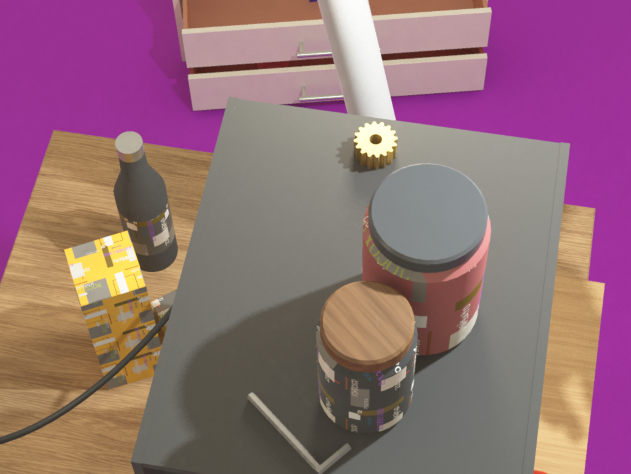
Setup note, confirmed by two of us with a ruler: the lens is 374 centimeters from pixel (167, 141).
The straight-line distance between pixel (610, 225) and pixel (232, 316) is 237.7 centimeters.
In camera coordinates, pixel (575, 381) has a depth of 215.2 centimeters.
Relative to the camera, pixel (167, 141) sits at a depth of 374 centimeters.
